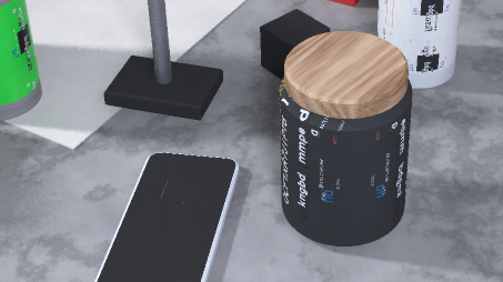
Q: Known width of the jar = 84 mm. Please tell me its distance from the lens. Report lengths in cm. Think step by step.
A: Physical size ≈ 8.4 cm (as stated)
Edge pixels: (280, 138), (409, 138)
Apparent size = 409 - 280 = 129 px
Focal length ≈ 990 px
Depth = focal length * physical size / apparent size = 990 * 8.4 / 129 = 64.5 cm
